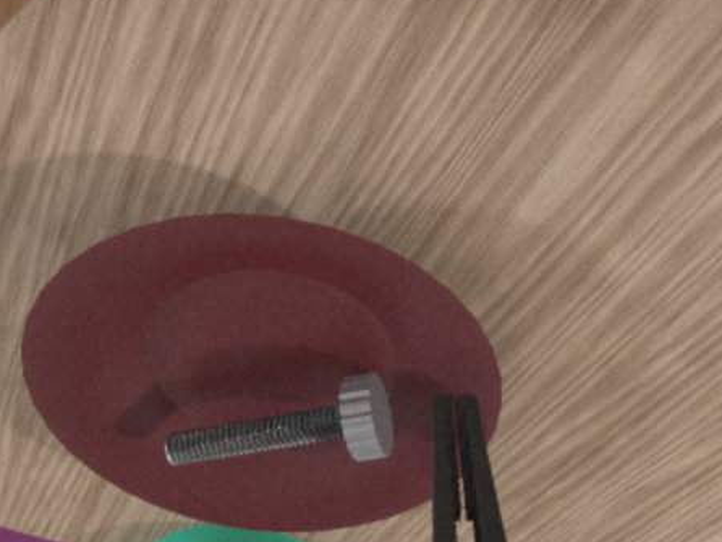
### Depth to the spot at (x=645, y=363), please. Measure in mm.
266 millimeters

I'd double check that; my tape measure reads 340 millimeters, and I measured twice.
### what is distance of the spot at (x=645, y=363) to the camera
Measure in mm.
340 millimeters

